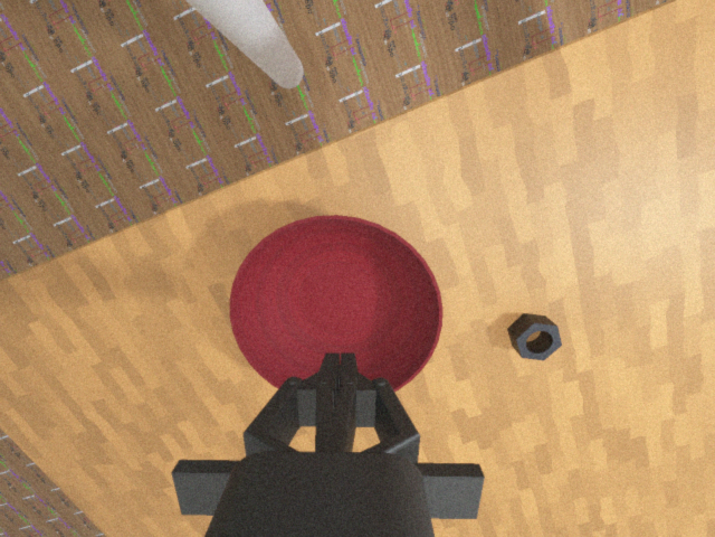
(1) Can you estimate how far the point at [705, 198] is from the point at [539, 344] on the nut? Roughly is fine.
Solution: ~18 centimeters.
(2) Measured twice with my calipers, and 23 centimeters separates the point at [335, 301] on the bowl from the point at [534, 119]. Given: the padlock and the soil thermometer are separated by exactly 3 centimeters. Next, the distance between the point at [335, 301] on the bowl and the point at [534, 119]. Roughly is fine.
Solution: 23 centimeters.
